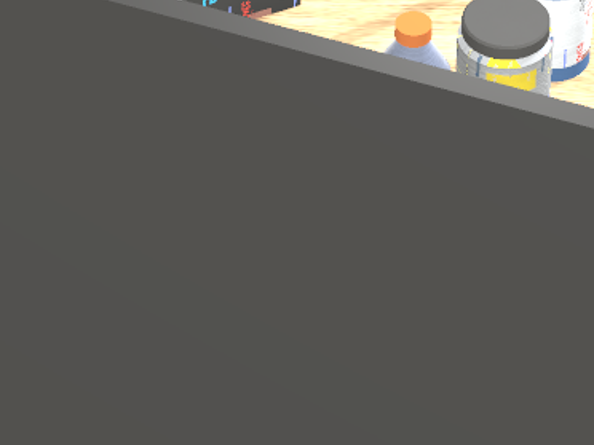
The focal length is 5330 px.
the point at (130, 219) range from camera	4 meters
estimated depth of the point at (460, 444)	4 meters
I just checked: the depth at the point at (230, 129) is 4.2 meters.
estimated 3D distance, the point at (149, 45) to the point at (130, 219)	0.2 meters
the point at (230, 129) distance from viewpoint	4.2 meters
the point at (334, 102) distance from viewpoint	4.1 meters
